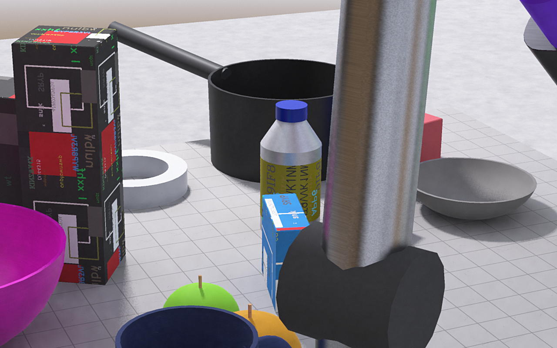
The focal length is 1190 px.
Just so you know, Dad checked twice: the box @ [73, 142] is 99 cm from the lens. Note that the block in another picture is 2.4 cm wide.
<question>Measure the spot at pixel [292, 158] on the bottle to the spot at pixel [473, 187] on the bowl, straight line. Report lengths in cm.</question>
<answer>24 cm</answer>
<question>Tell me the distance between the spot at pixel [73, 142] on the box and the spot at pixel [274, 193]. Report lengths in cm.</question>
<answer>21.6 cm</answer>
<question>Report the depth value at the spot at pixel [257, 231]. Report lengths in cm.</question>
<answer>114.9 cm</answer>
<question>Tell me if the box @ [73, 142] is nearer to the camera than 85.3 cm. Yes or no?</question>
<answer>No</answer>
